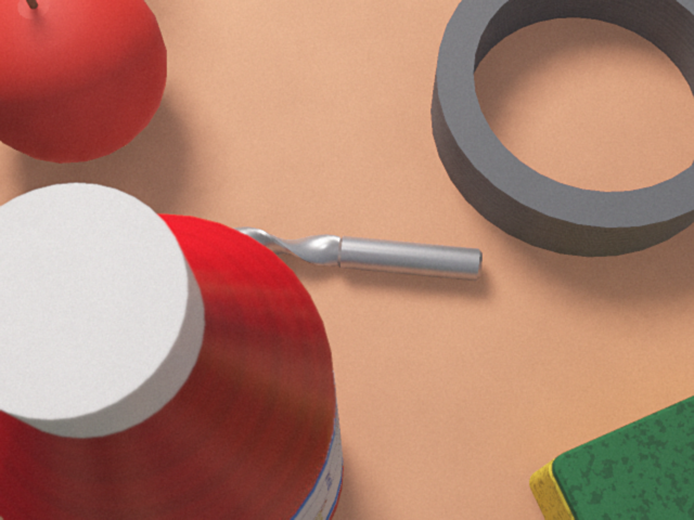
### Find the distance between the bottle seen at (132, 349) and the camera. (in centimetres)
About 10.8 cm

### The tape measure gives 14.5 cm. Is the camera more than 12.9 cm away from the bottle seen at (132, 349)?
Yes

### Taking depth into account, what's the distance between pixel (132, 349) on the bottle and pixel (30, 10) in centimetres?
About 22.9 cm

